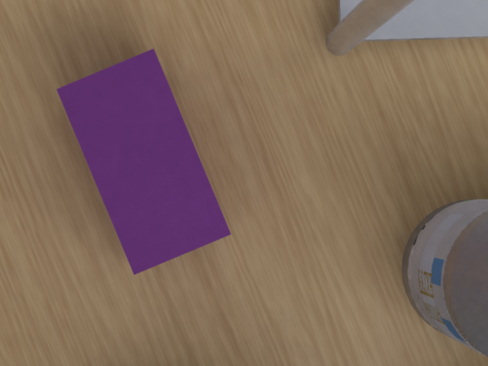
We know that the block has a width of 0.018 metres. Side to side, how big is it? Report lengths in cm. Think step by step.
Real span ≈ 1.8 cm (as stated)
No estimate is needed, so the answer is 1.8 cm.
